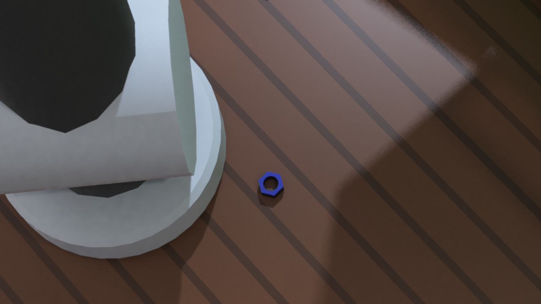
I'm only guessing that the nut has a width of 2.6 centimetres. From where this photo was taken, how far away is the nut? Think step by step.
Actual size ≈ 1.3 cm
Opposite edges: (260, 187), (282, 182)
Size in the image = √((282 - 260)² + (187 - 182)²) = 23 px
Focal length ≈ 1430 px
Depth = focal length × actual size / size in the image = 1430 × 1.3 / 23 = 80.8 cm
